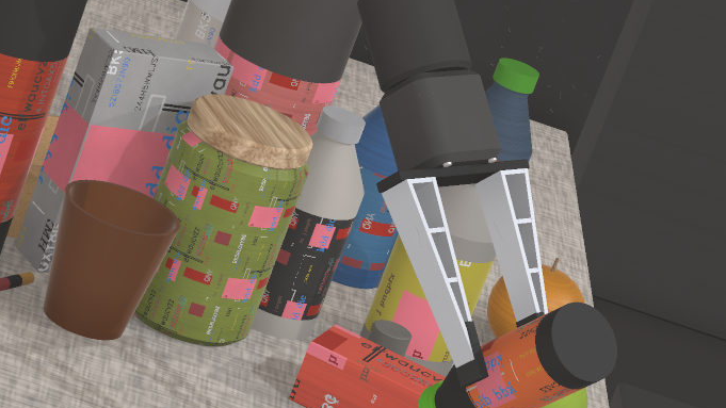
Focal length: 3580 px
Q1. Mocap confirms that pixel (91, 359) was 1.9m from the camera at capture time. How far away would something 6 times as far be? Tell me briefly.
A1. Going by the figure you gave, it's 11.4m.

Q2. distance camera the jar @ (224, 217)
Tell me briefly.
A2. It's 1.94m away.

